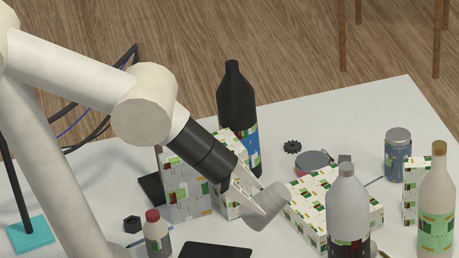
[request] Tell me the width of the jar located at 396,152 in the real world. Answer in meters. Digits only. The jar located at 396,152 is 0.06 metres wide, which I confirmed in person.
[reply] 0.06
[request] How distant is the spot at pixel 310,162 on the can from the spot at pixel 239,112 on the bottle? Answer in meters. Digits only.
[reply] 0.23
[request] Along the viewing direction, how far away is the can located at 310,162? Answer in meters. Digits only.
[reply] 2.3
